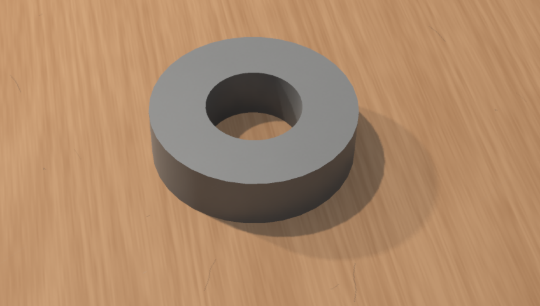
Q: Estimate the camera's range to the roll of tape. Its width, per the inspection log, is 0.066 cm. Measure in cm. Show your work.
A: 0.066 cm can't be right, so I'll go by the picture.
Physical size ≈ 6.6 cm
Opposite edges: (150, 130), (356, 130)
Size in pixels = 356 - 150 = 206 px
Focal length ≈ 1050 px
Distance from the camera = focal length × physical size / size in pixels = 1050 × 6.6 / 206 = 33.6 cm
